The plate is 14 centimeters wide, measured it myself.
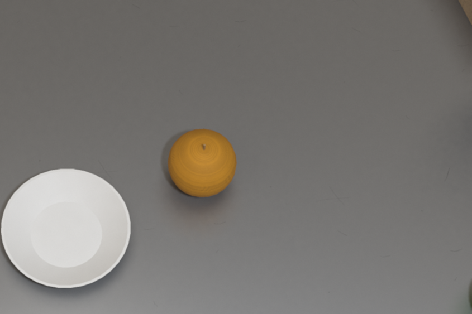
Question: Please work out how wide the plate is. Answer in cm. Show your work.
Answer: True size ≈ 14.0 cm (given)
So the width is 14.0 cm.
